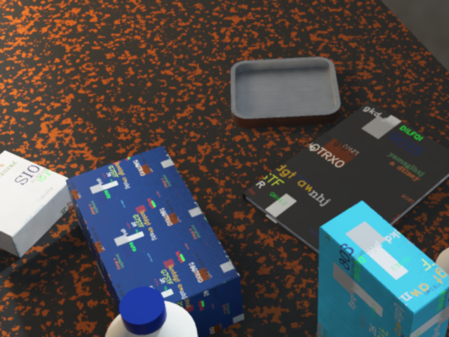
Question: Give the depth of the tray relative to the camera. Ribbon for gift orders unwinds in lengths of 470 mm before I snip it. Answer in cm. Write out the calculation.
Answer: Actual size ≈ 11.6 cm
Edges: (231, 95), (337, 89)
Size in pixels = sqrt((337 - 231)^2 + (95 - 89)^2) = 106 px
Focal length ≈ 790 px
Distance = focal length * actual size / size in pixels = 790 * 11.6 / 106 = 86.5 cm
